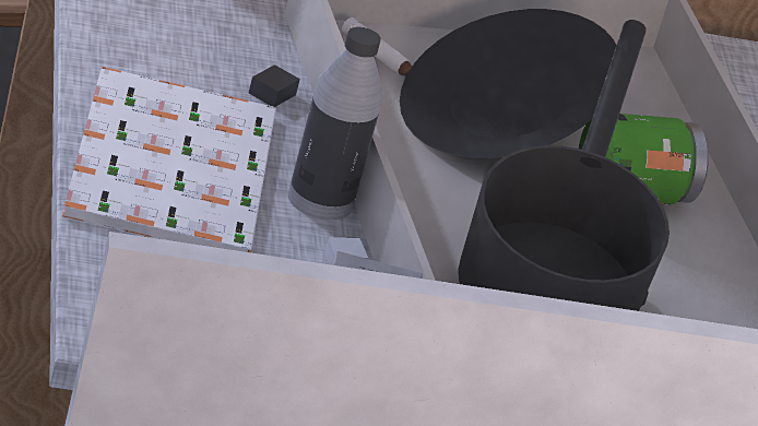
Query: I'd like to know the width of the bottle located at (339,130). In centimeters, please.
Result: Approximately 6 cm
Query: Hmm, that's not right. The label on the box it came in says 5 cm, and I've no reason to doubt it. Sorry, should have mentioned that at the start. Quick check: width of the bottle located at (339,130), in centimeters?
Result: 5 cm
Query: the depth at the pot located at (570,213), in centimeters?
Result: Approximately 257 cm
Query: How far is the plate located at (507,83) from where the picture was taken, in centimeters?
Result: Approximately 274 cm
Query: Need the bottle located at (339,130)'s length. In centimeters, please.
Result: Approximately 16 cm
